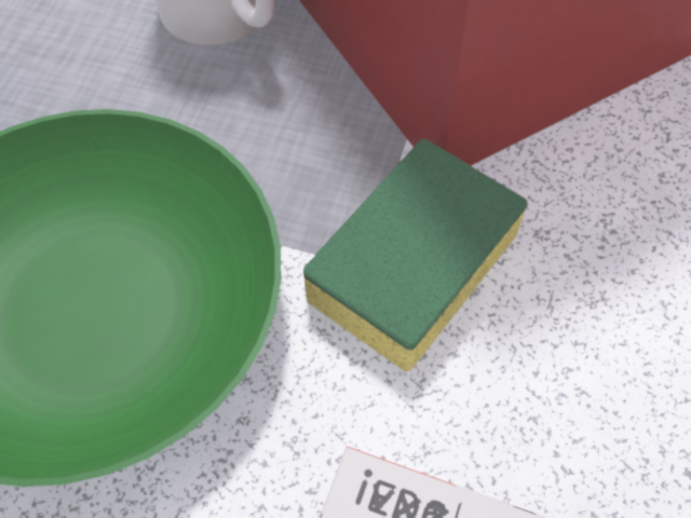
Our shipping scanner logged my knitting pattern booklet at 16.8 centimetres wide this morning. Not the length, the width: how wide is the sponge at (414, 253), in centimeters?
6.8 centimetres

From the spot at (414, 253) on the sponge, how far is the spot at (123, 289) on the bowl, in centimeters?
14.6 centimetres

